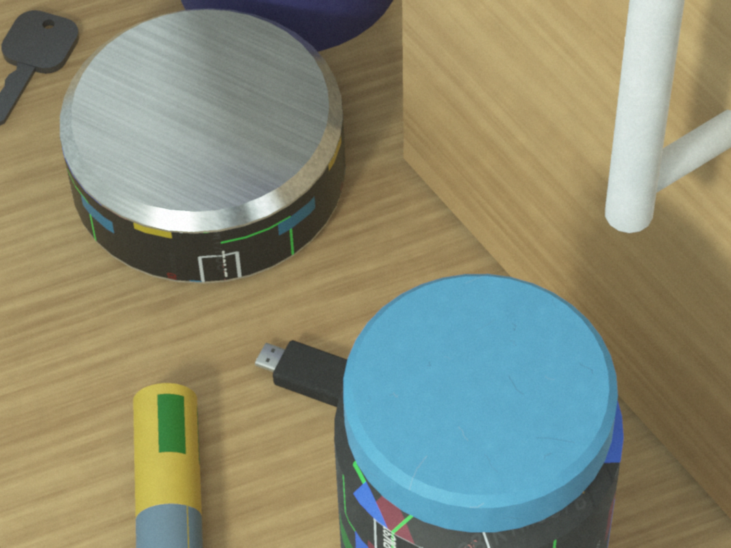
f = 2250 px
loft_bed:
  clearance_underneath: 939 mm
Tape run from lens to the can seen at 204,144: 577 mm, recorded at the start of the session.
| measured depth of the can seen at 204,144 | 577 mm |
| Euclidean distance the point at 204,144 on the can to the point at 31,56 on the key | 80 mm |
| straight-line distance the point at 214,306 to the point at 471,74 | 96 mm |
